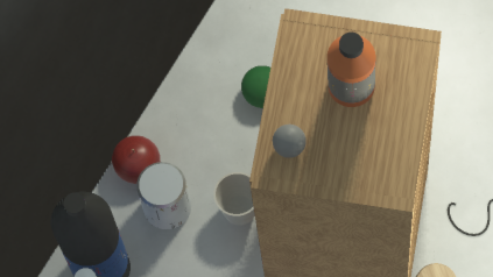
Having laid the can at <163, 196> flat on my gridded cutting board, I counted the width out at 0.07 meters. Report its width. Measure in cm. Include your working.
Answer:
Physical size ≈ 7.0 cm (given)
So the width is 7.0 cm.
